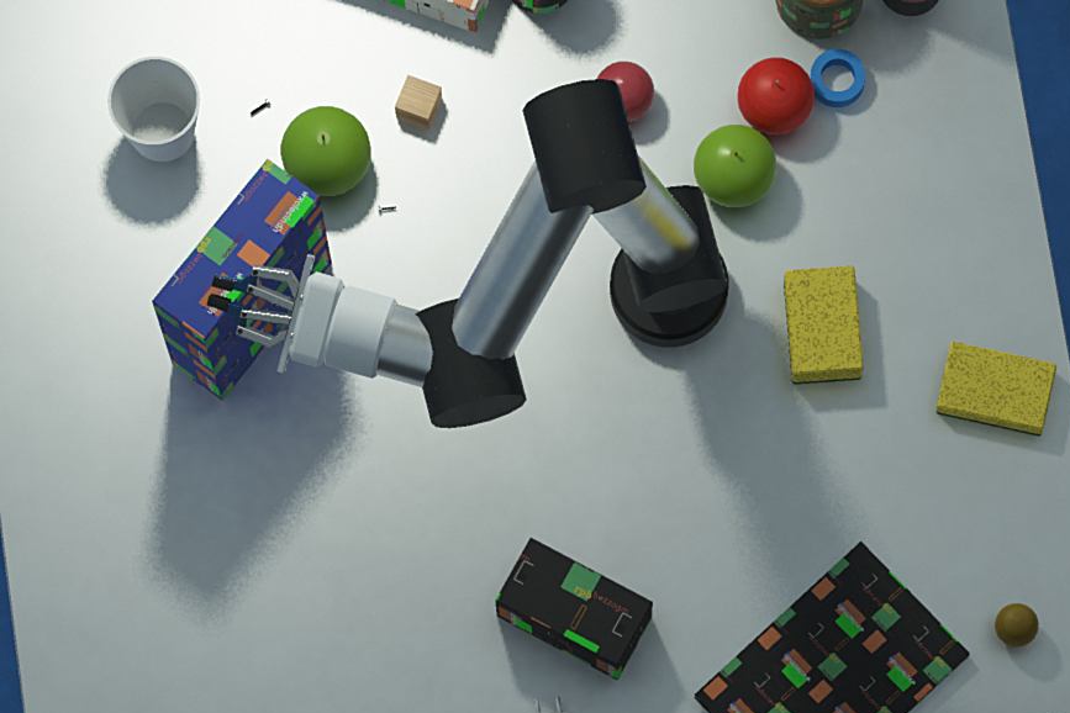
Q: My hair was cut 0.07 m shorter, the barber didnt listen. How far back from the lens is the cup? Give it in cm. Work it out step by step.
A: Physical size ≈ 9.4 cm
Edges: (121, 69), (191, 139)
Size in the image = √((191 - 121)² + (139 - 69)²) = 99 px
Focal length ≈ 5240 px
Depth = focal length · physical size / size in the image = 5240 · 9.4 / 99 = 497.5 cm
